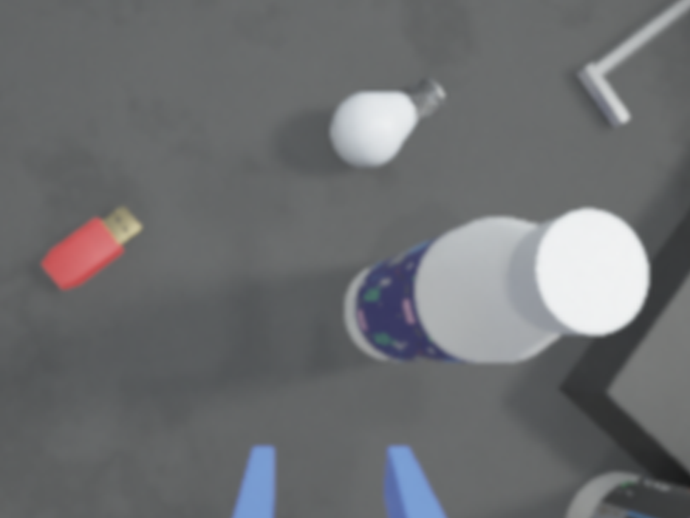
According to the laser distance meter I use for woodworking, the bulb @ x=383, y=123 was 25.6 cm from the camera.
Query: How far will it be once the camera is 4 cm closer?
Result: 21.6 cm
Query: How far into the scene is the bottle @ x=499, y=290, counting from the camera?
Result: 16.5 cm
